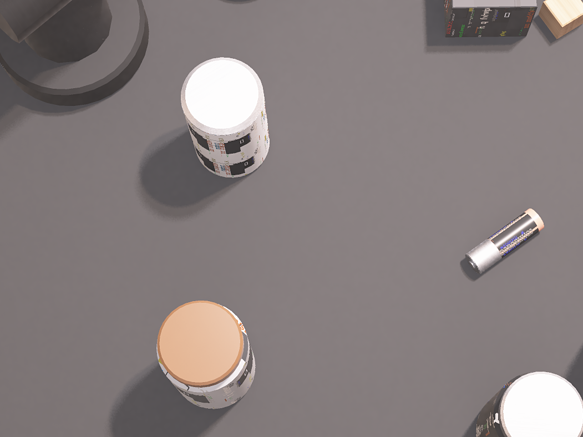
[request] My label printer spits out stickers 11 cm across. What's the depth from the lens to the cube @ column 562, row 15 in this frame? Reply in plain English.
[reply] The cube @ column 562, row 15 sits 110 cm from the camera.
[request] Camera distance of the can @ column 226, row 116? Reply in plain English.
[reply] Relative to the camera, the can @ column 226, row 116 sits at a depth of 99 cm.
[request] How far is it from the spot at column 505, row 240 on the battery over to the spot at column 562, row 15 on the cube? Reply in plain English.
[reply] A string stretched from the spot at column 505, row 240 on the battery to the spot at column 562, row 15 on the cube would measure 21 cm.
